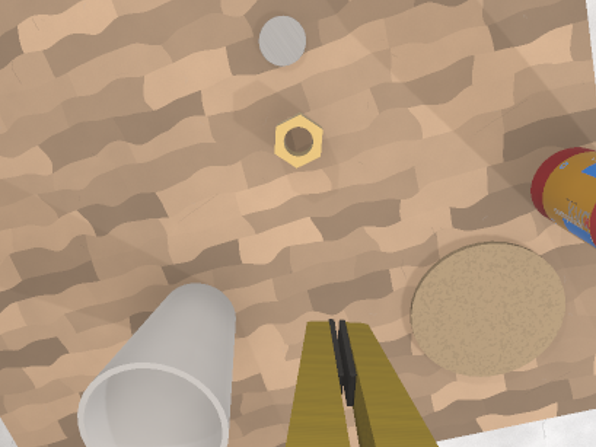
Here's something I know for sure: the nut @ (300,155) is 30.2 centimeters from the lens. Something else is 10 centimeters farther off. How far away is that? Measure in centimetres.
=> 40.2
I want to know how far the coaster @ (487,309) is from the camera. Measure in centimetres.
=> 34.1
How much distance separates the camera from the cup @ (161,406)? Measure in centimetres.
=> 29.9
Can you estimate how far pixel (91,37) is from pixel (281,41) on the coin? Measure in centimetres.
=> 11.7
